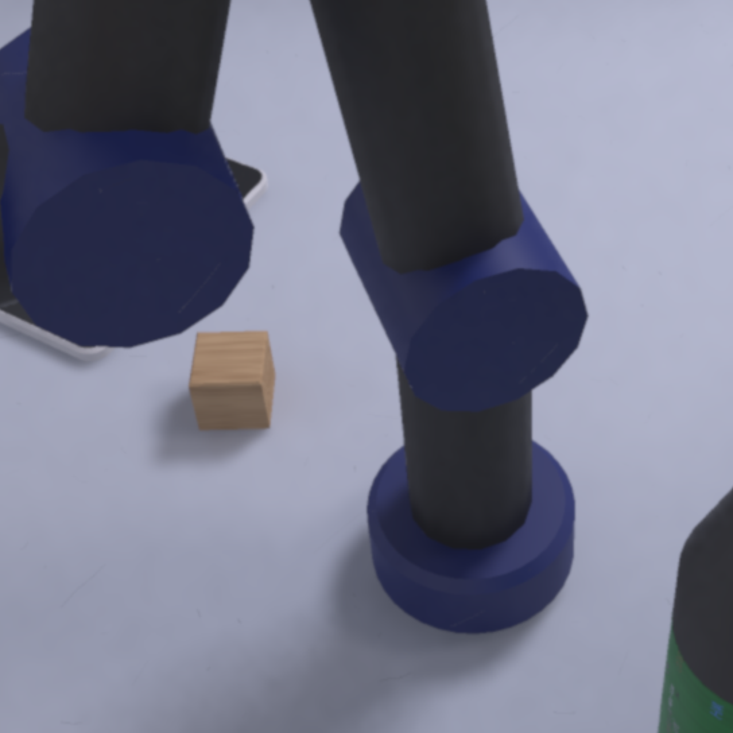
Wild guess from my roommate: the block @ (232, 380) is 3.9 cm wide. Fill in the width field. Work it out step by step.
Depth ≈ 63.4 cm
Edges: (190, 379), (274, 379)
Size in pixels = 274 − 190 = 84 px
Focal length ≈ 1490 px
True size = depth × size in pixels / focal length = 63.4 × 84 / 1490 = 3.6 cm
